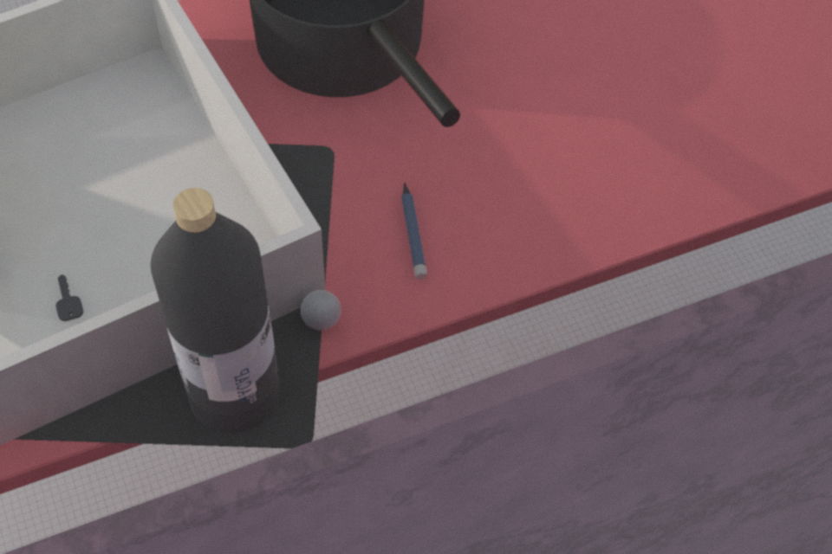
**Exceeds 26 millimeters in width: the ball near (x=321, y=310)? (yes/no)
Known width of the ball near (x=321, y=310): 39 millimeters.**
yes

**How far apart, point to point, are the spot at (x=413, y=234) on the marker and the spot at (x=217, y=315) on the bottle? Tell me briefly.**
Straight line: 344 millimeters.

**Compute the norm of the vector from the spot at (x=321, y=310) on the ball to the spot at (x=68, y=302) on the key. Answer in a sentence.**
I get 258 millimeters.

